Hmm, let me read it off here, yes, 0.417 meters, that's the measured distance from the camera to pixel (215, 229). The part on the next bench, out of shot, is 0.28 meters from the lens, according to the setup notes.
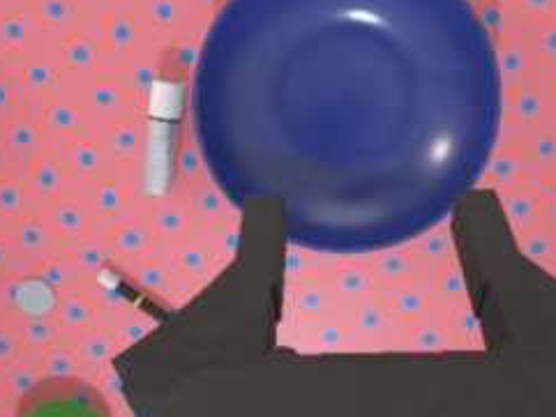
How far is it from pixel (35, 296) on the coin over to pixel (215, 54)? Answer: approximately 0.255 meters
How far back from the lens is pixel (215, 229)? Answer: 0.417 meters
